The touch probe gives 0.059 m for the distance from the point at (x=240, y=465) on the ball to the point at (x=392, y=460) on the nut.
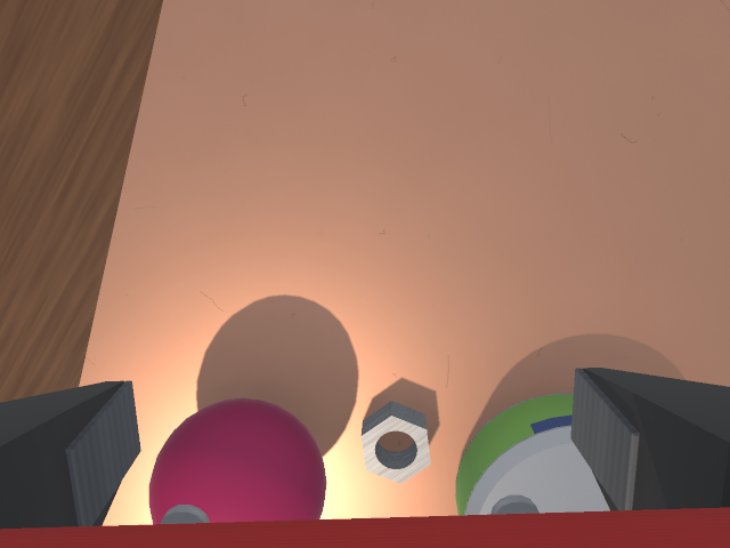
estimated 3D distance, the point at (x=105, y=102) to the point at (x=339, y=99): 0.071 m.
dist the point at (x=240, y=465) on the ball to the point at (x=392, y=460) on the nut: 0.059 m.
